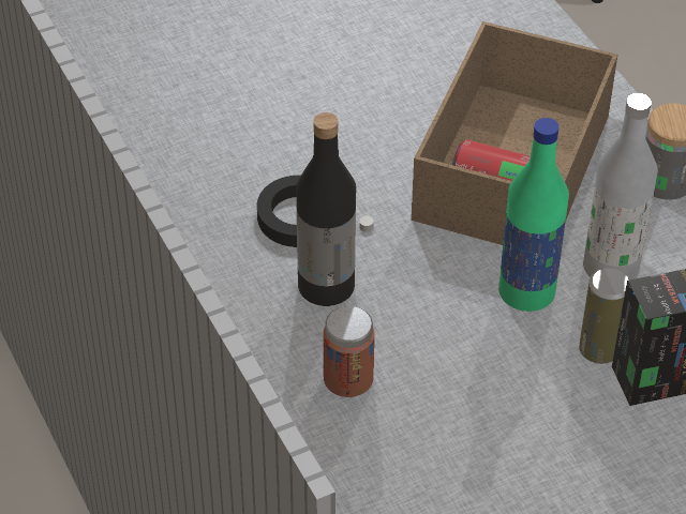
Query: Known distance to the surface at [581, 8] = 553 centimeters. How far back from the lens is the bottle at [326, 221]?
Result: 304 centimeters.
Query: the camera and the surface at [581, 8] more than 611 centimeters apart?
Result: No.
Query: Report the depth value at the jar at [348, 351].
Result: 297 centimeters.
